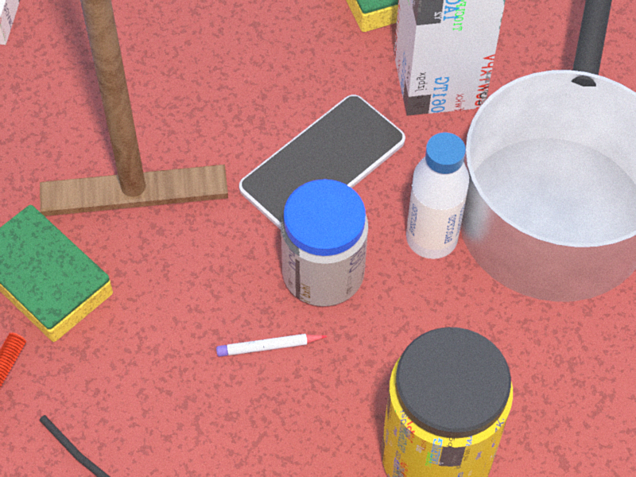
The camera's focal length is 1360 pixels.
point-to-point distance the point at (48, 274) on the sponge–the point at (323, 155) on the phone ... 26cm.
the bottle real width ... 4cm.
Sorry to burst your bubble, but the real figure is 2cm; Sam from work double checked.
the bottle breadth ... 2cm.
